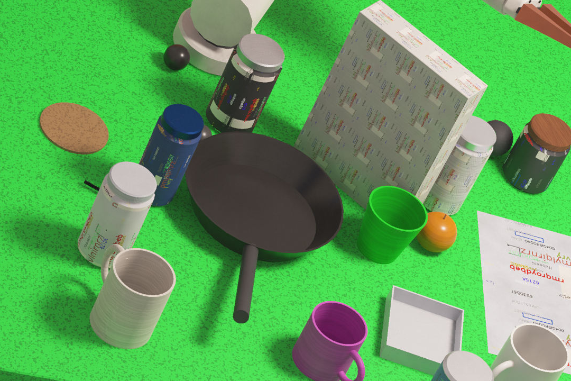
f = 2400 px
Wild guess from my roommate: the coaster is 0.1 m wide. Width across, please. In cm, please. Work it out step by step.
Depth ≈ 342.8 cm
Endpoints: (42, 112), (105, 144)
Size in pixels = √((105 - 42)² + (144 - 112)²) = 71 px
Actual size = depth · size in pixels / focal length = 342.8 · 71 / 2400 = 10.1 cm
